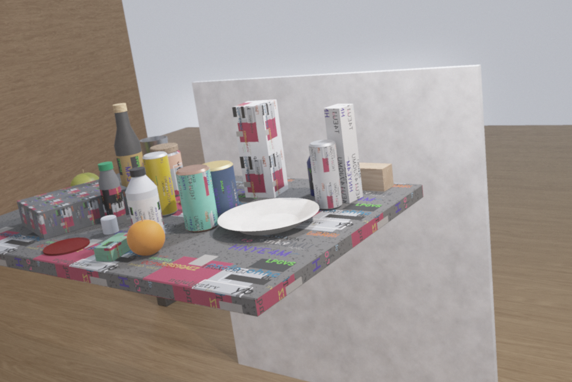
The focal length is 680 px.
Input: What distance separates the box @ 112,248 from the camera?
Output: Looks like 1.23 m.
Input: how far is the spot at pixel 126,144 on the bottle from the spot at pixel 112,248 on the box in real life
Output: Roughly 0.4 m.
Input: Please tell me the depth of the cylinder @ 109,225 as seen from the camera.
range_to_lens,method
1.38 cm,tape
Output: That 1.38 cm doesn't fit this picture. I'd estimate 1.38 m.
